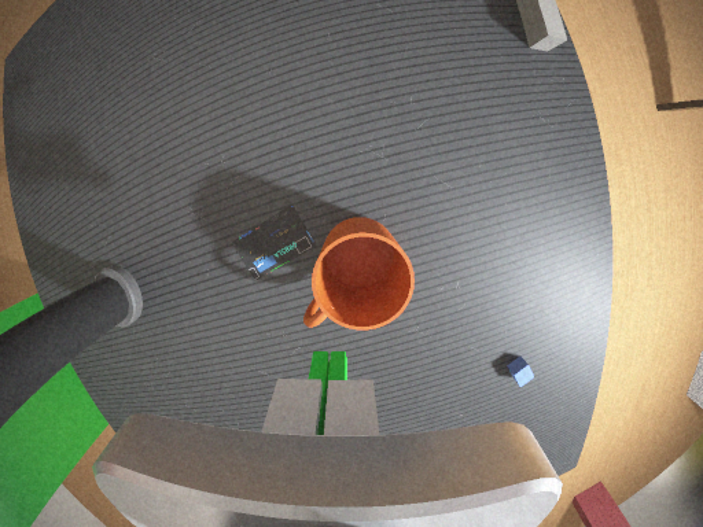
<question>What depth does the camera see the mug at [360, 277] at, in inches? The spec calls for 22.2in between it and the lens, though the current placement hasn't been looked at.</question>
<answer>About 13.6in.</answer>
